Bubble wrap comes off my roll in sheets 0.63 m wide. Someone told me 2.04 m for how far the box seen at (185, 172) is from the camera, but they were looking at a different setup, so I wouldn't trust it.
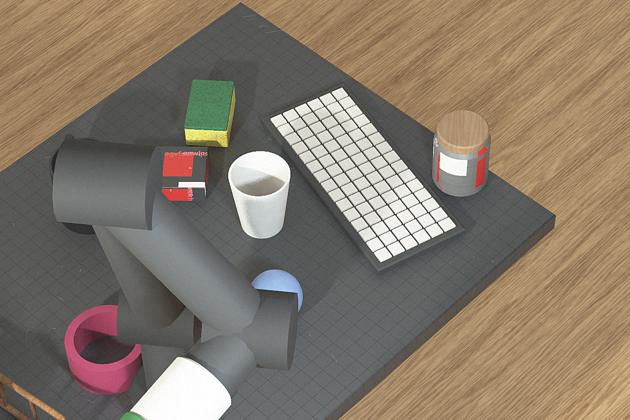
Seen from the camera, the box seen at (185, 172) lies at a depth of 2.27 m.
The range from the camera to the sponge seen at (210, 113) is 2.32 m.
